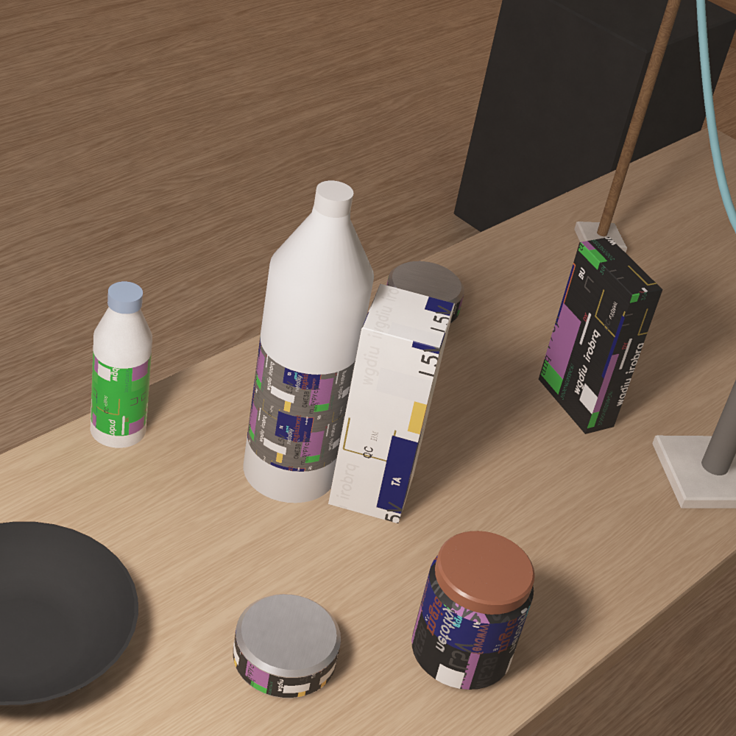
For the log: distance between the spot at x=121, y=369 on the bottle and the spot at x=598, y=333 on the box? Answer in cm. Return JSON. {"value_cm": 46.4}
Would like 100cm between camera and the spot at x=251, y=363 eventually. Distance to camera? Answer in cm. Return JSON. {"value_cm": 142.1}
